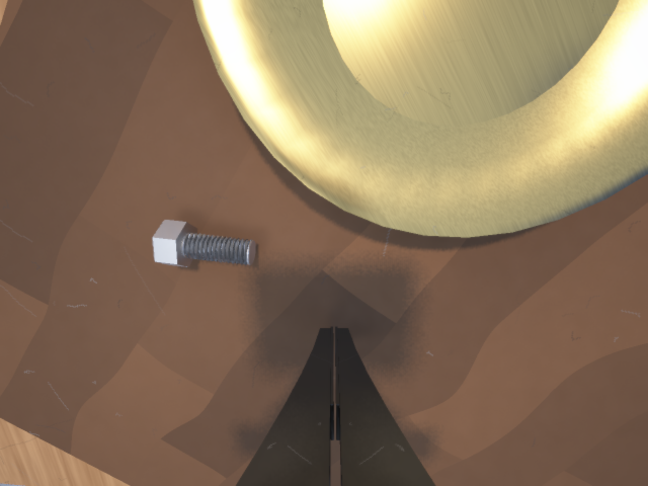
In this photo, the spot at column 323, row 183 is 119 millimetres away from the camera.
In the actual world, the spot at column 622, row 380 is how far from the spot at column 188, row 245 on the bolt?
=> About 251 millimetres.
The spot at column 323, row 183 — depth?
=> 119 millimetres.
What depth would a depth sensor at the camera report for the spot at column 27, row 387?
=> About 197 millimetres.
